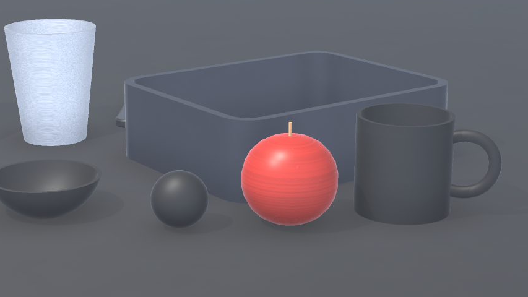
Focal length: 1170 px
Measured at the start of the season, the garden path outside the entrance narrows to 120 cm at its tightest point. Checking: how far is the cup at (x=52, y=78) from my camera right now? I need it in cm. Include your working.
Physical span ≈ 6.9 cm
Opposite edges: (13, 82), (90, 82)
Span in pixels = 90 - 13 = 77 px
Depth = focal length × physical span / span in pixels = 1170 × 6.9 / 77 = 104.8 cm
